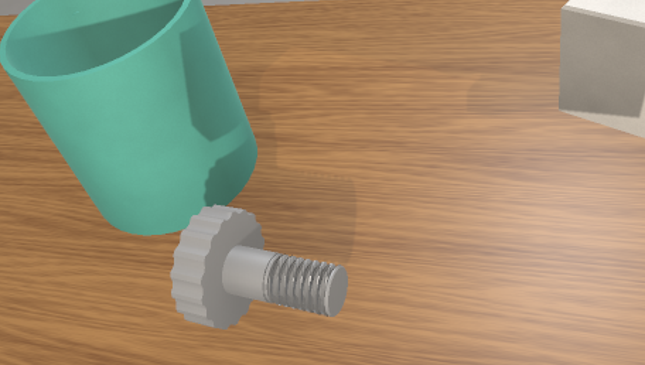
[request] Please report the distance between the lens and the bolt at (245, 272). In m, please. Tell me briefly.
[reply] Somewhere near 0.27 m.
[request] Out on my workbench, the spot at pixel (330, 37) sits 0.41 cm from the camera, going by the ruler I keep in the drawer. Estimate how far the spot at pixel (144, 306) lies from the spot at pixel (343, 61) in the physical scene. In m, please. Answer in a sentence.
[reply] It comes to 0.18 m.
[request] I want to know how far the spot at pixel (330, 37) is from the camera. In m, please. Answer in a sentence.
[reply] 0.41 cm can't be right. It looks like about 0.41 m.
